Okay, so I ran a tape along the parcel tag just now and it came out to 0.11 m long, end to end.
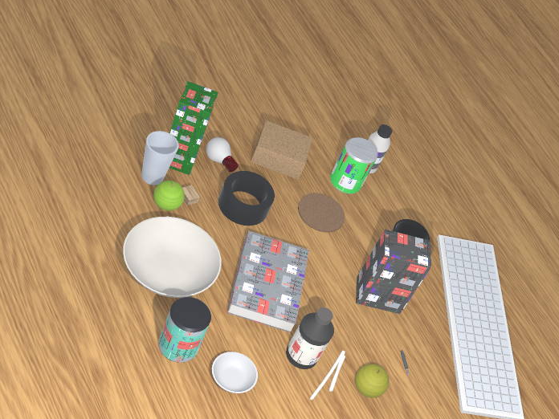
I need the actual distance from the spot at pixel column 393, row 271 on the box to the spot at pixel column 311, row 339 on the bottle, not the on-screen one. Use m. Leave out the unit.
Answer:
0.24
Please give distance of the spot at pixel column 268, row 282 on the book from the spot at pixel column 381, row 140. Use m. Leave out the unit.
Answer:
0.46
